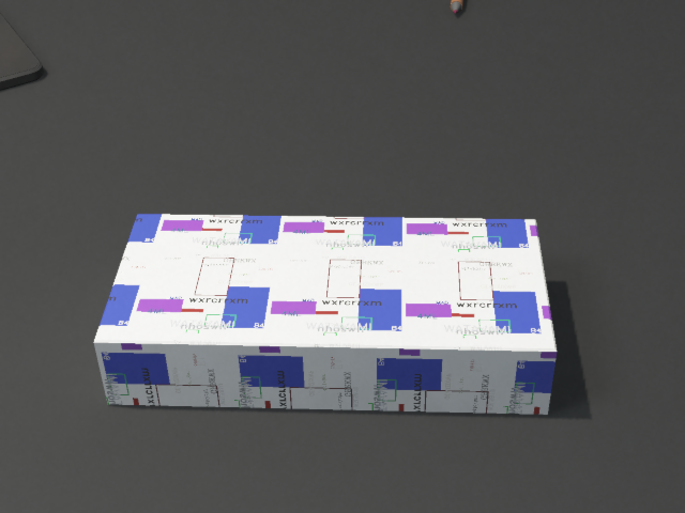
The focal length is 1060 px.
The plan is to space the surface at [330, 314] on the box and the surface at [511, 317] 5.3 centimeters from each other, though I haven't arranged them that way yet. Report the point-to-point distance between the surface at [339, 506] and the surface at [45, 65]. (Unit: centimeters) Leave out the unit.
39.3
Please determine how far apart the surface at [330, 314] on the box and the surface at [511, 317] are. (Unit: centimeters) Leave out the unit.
7.1
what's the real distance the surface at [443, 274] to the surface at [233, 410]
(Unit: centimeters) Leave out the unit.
10.3
